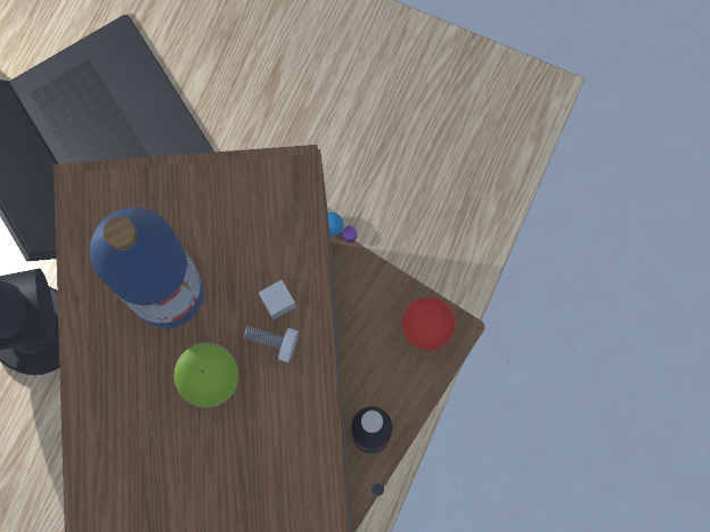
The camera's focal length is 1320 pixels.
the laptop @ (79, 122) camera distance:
2.16 m.
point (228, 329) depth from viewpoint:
1.55 m.
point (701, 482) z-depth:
2.72 m.
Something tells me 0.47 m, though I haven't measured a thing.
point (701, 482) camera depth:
2.72 m.
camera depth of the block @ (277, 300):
1.53 m.
